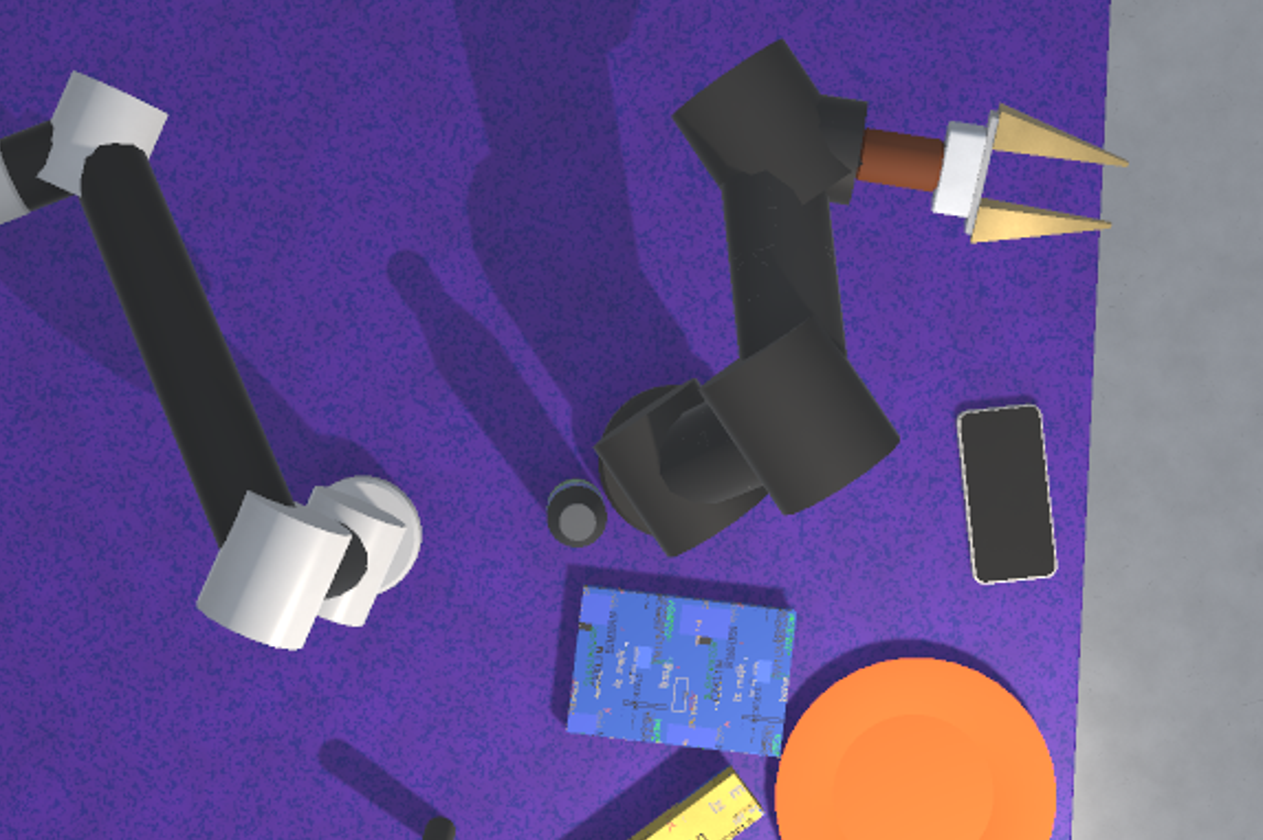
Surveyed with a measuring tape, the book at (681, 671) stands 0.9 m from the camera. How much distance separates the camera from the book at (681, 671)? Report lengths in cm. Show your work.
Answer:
Depth: about 90.0 cm (your figure)
No estimate is needed, so the answer is 90.0 cm.
